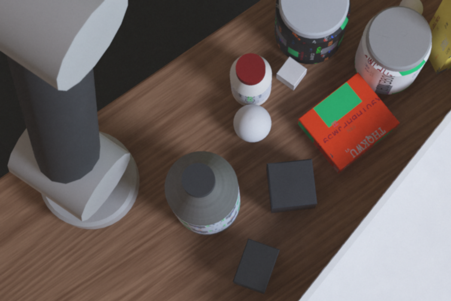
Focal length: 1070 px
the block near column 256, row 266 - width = 34 mm
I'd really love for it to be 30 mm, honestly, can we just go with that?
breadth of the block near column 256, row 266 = 34 mm
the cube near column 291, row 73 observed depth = 1126 mm
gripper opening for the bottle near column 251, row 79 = 41 mm
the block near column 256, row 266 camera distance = 1073 mm
